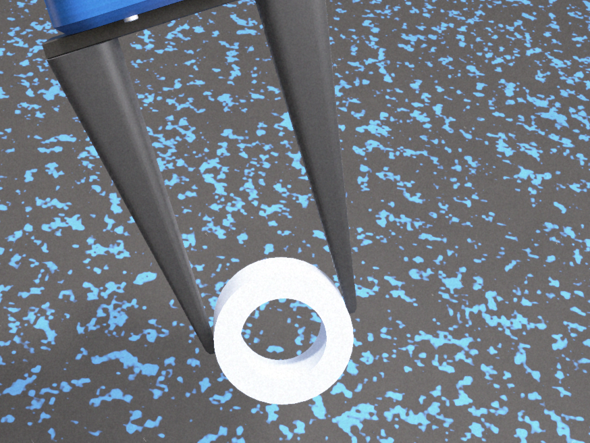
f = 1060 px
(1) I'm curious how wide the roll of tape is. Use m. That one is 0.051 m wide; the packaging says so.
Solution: 0.051 m
